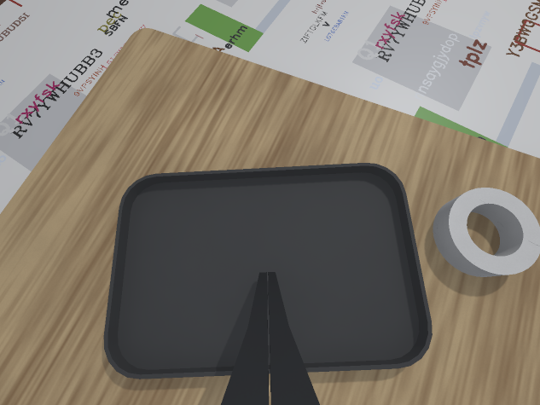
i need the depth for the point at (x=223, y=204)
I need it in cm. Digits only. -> 20.1
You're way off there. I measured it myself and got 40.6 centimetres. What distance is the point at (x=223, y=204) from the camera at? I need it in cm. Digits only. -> 40.6
